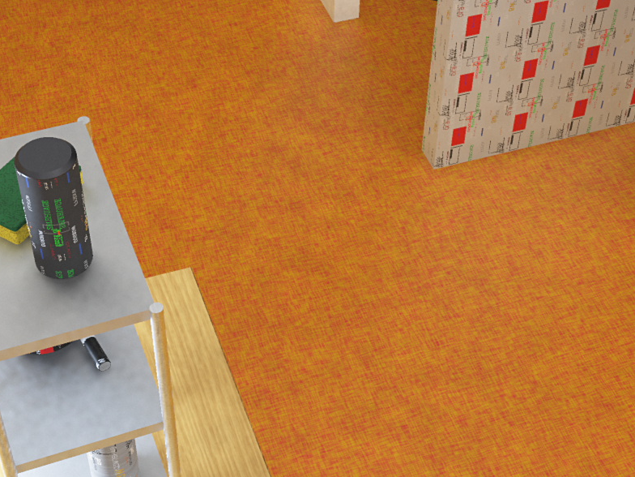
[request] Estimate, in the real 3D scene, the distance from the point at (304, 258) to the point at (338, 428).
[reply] ~45.1 cm.
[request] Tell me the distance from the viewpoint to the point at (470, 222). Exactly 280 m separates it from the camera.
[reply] About 279.4 cm, going by the photo. Is 280 m a typo?
